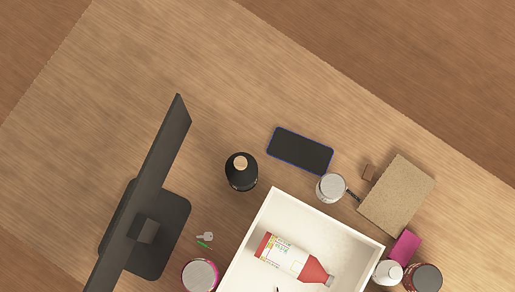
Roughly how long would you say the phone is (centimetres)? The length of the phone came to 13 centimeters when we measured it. 13
